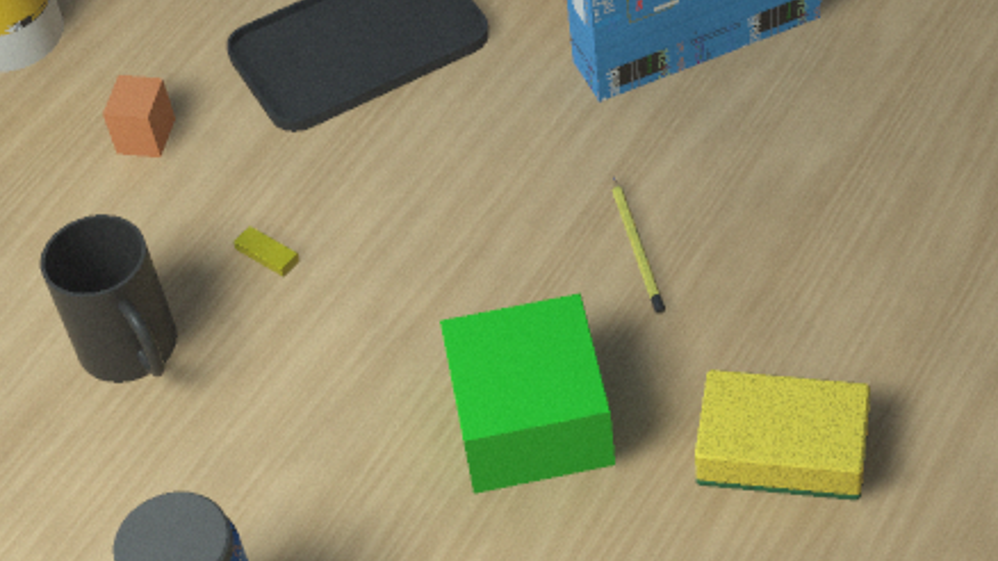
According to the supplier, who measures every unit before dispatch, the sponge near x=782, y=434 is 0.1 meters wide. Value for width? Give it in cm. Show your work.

Actual size = 10.0 cm (given)
So the width is 10.0 cm.
